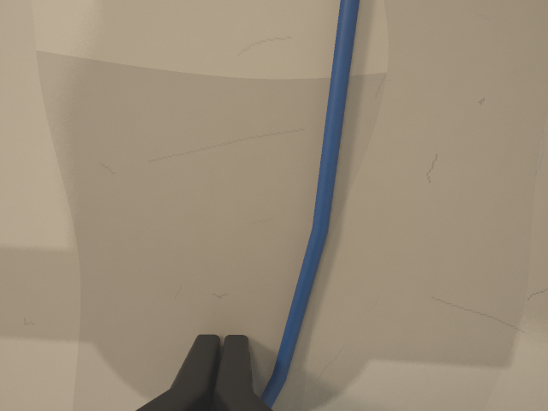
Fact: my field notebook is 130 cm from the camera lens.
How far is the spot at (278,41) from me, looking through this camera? Close to 8 cm.
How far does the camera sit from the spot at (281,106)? 8.3 cm, roughly.
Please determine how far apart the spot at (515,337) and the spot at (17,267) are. My estimate is 11.7 cm.
